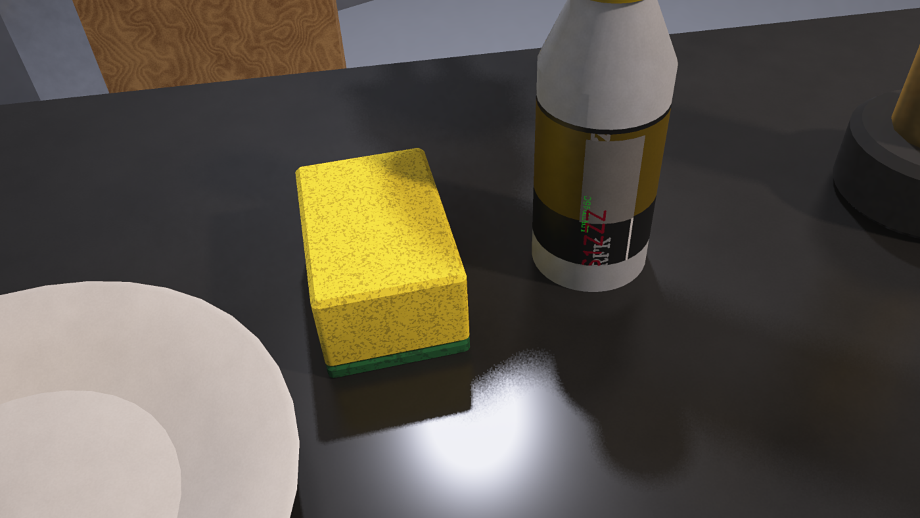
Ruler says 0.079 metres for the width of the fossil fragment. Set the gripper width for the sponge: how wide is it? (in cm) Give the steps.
Distance ≈ 27.9 cm
Edge pixels: (306, 274), (455, 244)
Size in the image = √((455 - 306)² + (274 - 244)²) = 152 px
Focal length ≈ 770 px
Physical size = distance × size in the image / focal length = 27.9 × 152 / 770 = 5.5 cm
